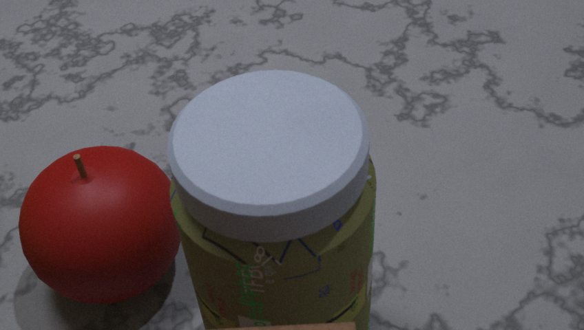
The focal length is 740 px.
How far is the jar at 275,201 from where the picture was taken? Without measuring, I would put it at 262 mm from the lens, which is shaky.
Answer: 182 mm
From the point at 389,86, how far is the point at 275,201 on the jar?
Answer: 207 mm
